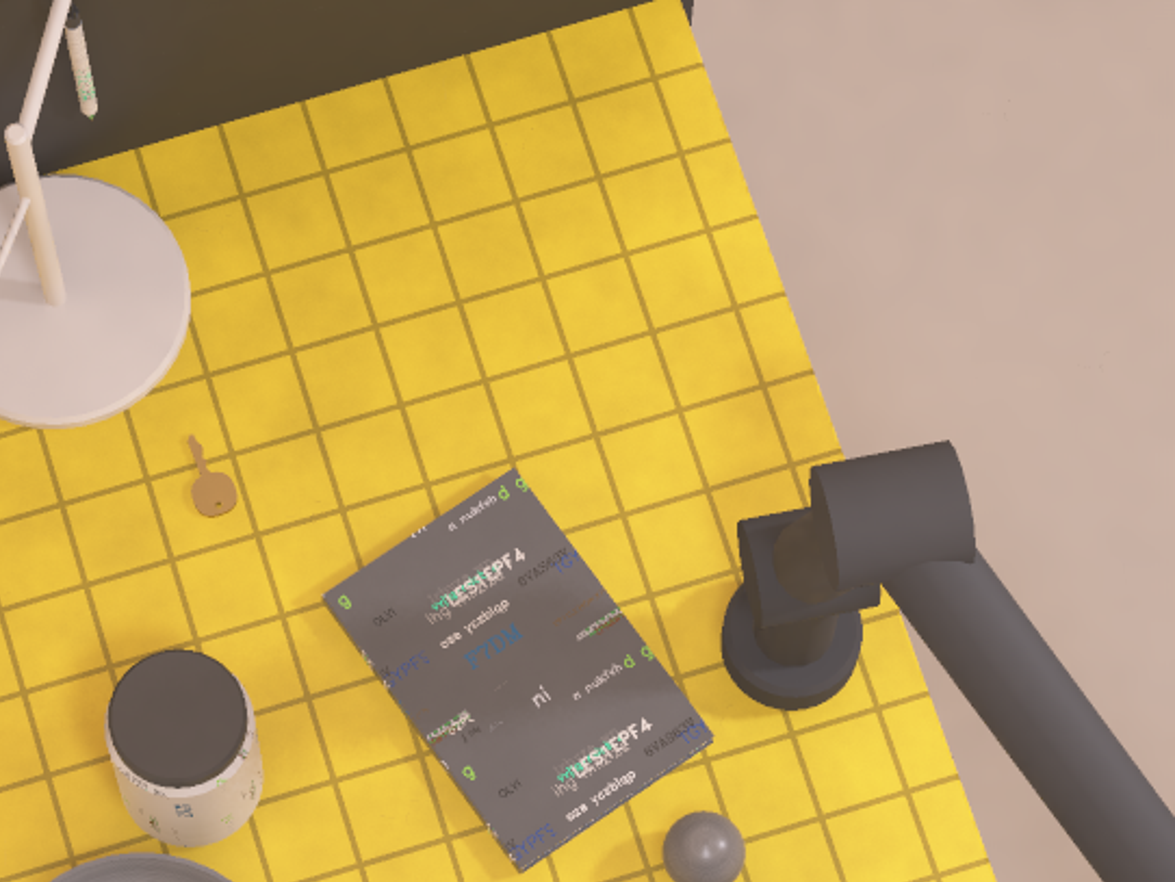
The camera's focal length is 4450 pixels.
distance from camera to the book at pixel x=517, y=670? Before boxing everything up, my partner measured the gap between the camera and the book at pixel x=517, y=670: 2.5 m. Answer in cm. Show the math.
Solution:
Depth ≈ 250.0 cm (from the question)
No estimate is needed, so the answer is 250.0 cm.
